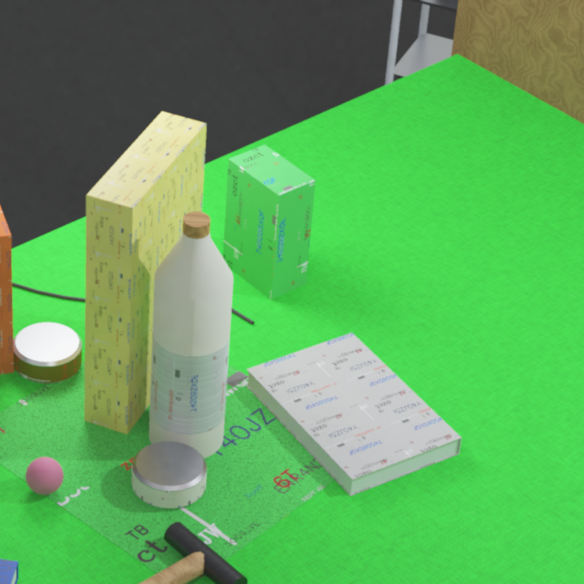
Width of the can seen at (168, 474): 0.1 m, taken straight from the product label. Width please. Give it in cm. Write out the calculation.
Physical span = 10.0 cm (your figure)
No estimate is needed, so the answer is 10.0 cm.
